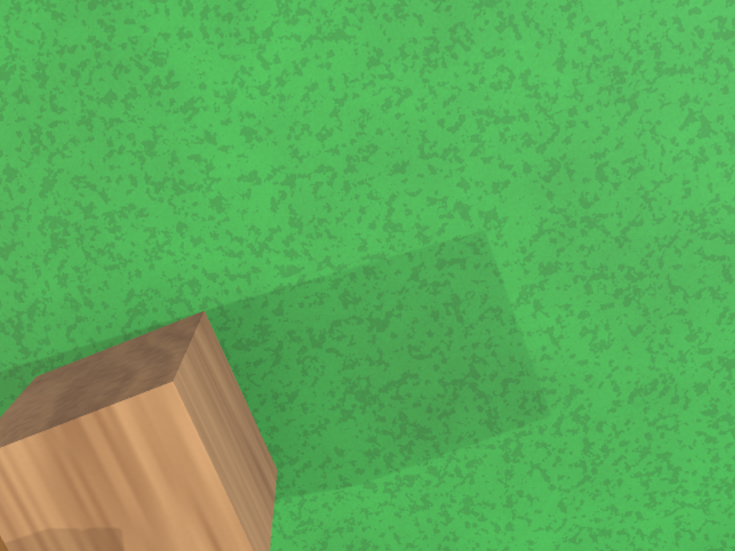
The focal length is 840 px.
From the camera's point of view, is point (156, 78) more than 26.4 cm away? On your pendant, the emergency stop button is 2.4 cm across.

no

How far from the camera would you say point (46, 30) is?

20.6 cm

